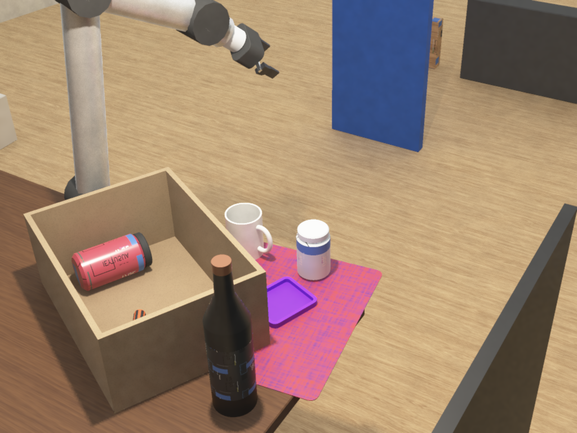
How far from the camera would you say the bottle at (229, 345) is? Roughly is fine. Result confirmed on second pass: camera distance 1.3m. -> 1.3m
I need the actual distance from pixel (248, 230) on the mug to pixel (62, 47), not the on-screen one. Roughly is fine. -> 3.3m
